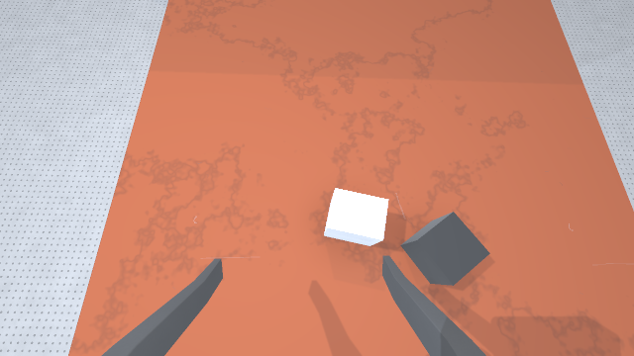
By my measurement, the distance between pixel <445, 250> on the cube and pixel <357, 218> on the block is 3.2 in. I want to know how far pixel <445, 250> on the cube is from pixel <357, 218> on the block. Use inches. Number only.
3.2

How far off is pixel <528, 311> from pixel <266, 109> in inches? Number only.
13.6

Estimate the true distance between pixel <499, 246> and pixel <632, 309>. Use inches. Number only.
5.2

